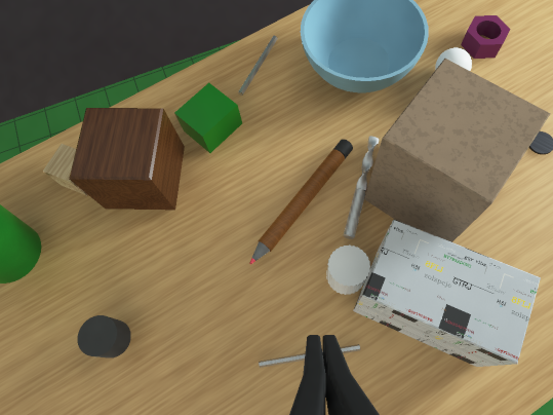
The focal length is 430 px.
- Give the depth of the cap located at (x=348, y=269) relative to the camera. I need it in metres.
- Estimated at 0.283 metres.
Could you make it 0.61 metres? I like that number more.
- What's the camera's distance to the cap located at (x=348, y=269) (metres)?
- 0.283 metres, roughly.
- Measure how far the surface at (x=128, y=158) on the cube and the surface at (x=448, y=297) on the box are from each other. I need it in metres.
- Close to 0.225 metres.
